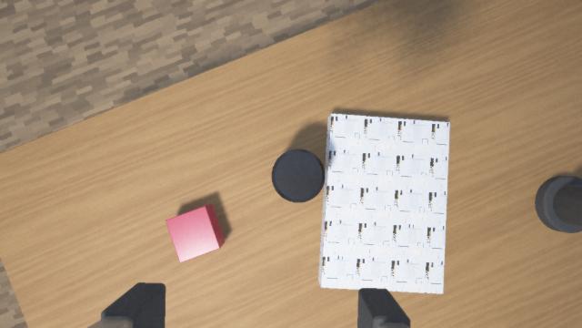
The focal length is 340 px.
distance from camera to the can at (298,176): 412 mm.
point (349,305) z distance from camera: 528 mm.
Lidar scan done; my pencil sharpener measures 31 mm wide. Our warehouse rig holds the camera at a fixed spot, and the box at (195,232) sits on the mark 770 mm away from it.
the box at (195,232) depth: 770 mm.
